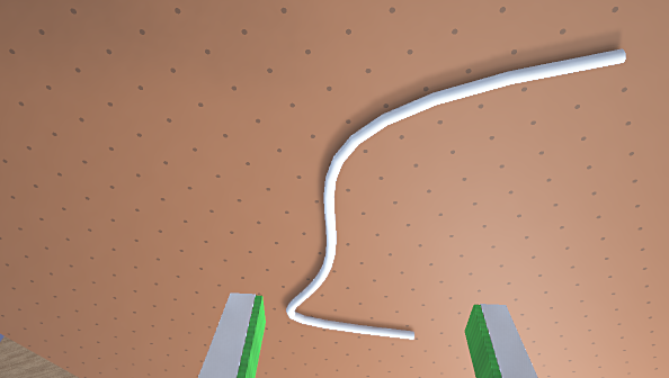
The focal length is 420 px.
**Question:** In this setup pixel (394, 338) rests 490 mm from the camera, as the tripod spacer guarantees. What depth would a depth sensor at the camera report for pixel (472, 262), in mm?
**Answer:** 398 mm

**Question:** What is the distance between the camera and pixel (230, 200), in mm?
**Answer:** 358 mm

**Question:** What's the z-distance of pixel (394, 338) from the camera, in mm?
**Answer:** 490 mm

